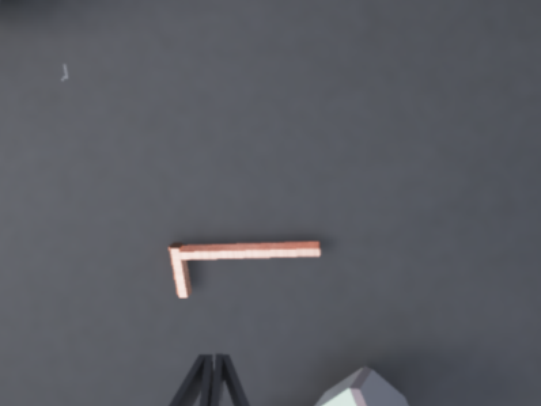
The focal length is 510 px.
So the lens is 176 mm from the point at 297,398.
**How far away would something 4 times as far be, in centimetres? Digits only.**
70.4

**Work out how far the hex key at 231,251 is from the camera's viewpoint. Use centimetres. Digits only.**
14.6

